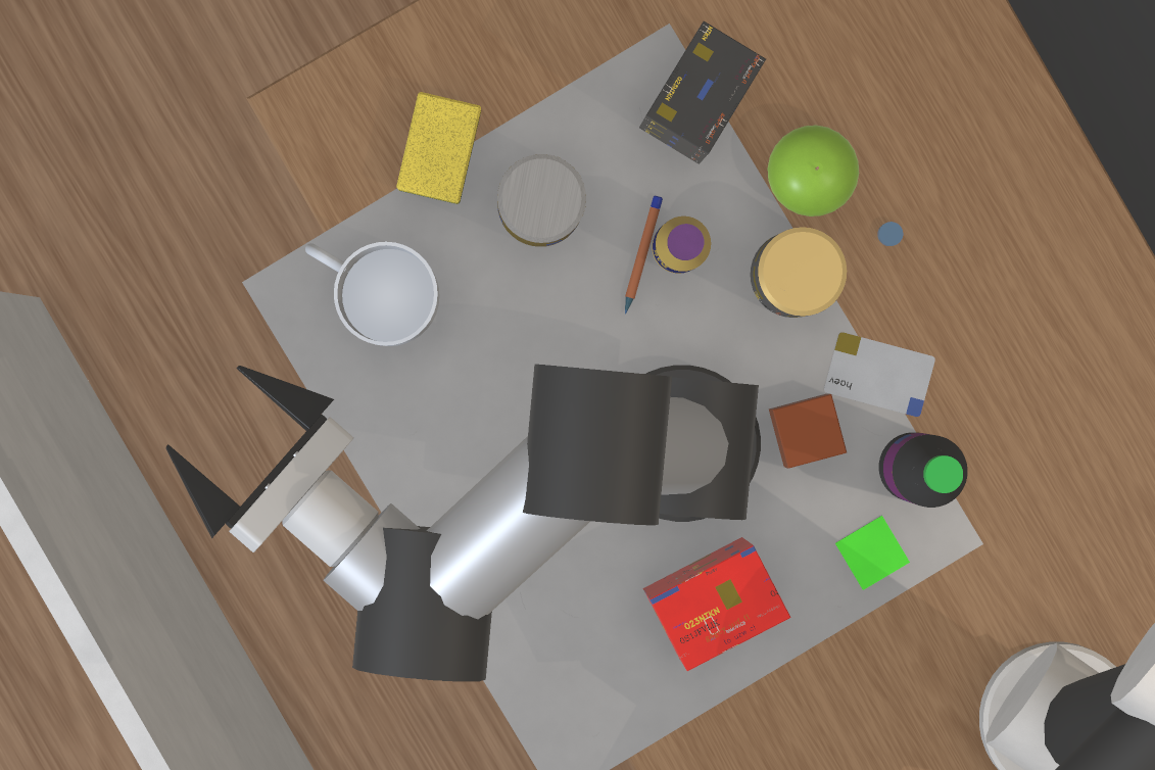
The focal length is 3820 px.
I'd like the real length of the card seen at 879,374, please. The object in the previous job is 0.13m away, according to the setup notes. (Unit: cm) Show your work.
Distance from the camera ≈ 329.2 cm
Edges: (831, 361), (928, 387)
Size in pixels = √((928 − 831)² + (387 − 361)²) = 100 px
Physical size = distance from the camera × size in pixels ÷ focal length = 329.2 × 100 ÷ 3820 = 8.6 cm
